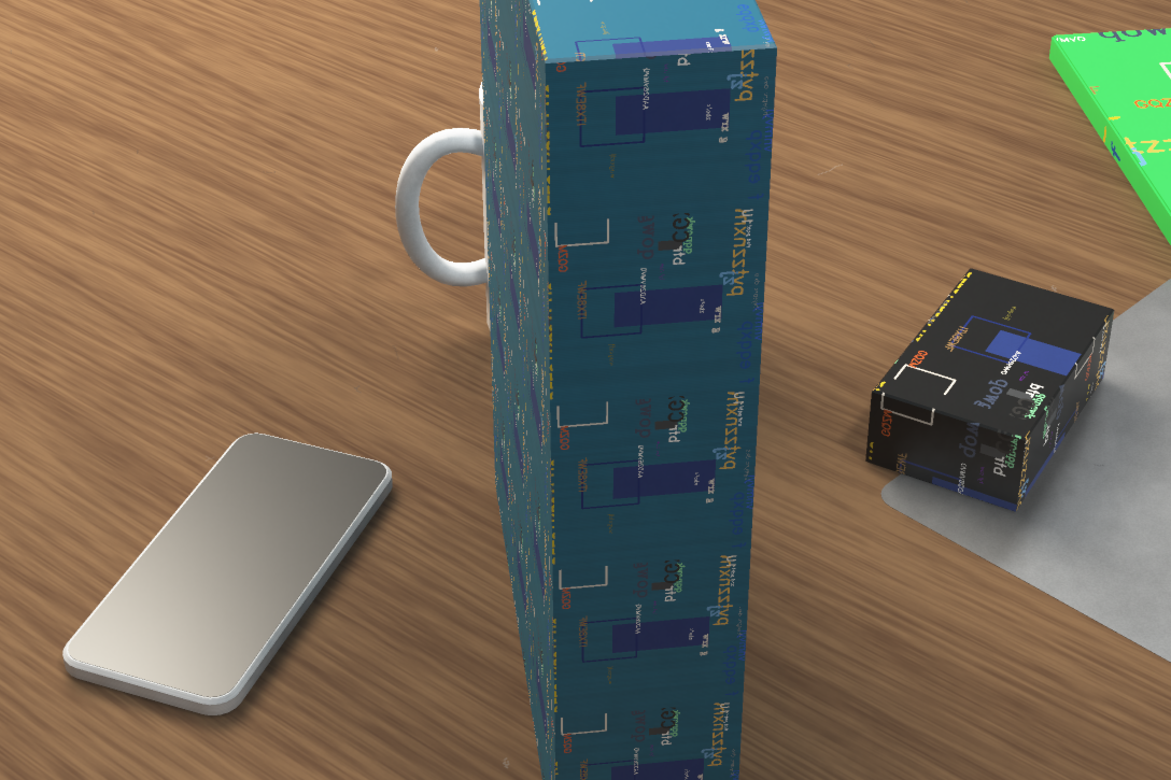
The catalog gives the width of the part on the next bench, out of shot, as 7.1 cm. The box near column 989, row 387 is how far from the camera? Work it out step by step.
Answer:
Actual span ≈ 7.7 cm
Edge pixels: (901, 355), (1078, 415)
Apparent span = √((1078 - 901)² + (415 - 355)²) = 187 px
Focal length ≈ 2150 px
Distance = focal length × actual span / apparent span = 2150 × 7.7 / 187 = 88.5 cm
